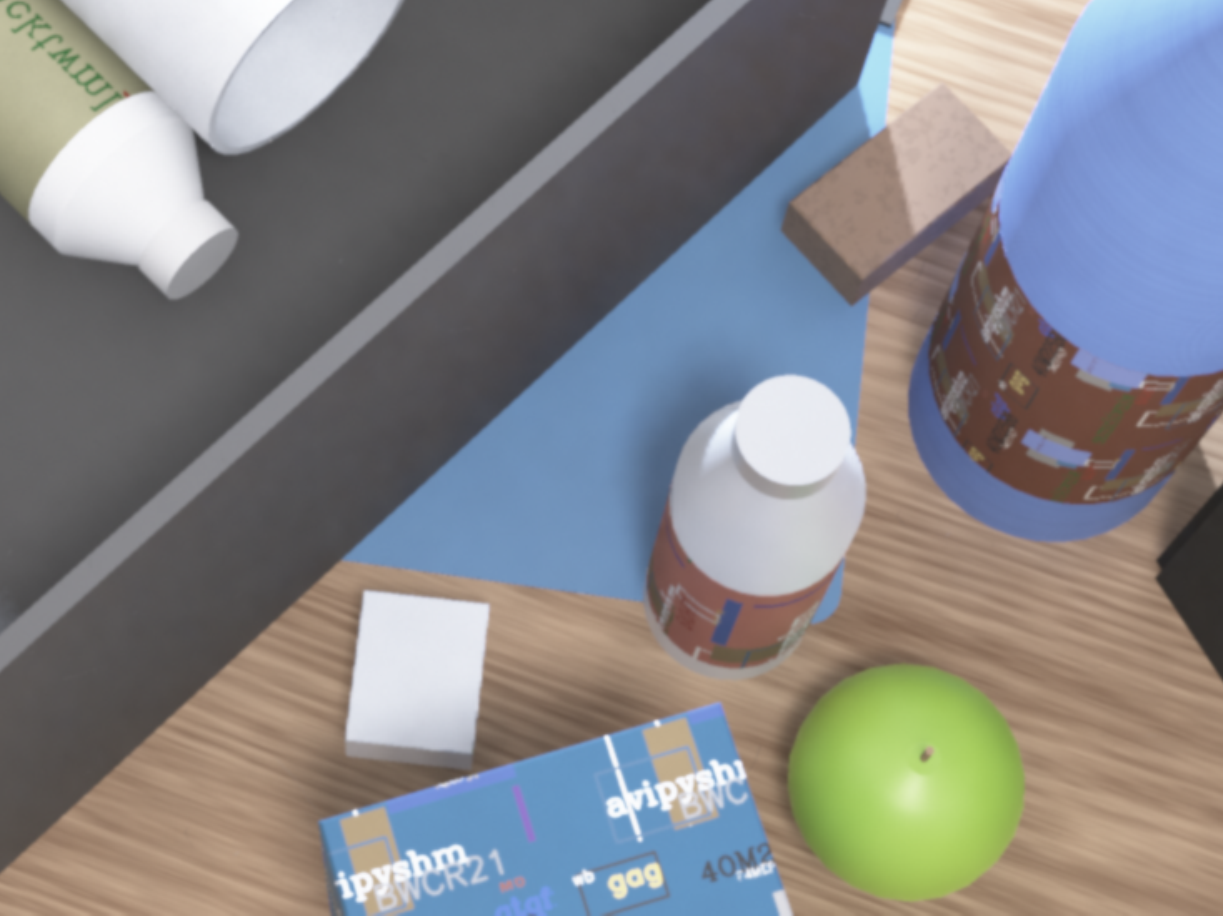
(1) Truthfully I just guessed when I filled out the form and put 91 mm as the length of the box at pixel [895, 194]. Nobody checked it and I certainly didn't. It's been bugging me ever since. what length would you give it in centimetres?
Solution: approx. 7.2 centimetres
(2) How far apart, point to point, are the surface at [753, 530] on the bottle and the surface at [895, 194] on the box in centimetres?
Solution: approx. 18.9 centimetres
